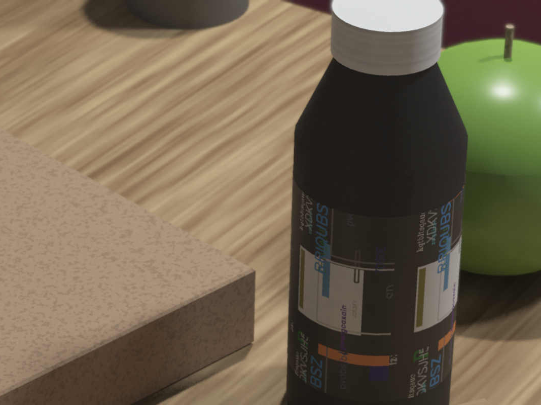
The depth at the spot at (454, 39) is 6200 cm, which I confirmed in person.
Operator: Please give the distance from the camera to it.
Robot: Roughly 137.2 cm. The 6200 cm figure must have the wrong number or unit.
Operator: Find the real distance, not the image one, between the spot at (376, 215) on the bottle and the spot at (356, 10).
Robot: 5.6 cm
